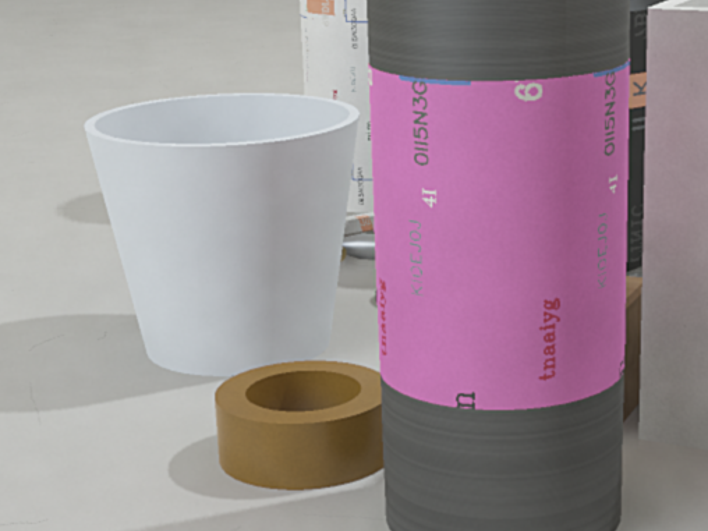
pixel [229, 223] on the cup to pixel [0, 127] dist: 18.5 in
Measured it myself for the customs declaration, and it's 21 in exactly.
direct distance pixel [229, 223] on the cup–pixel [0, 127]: 21 in
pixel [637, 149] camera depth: 25.7 in
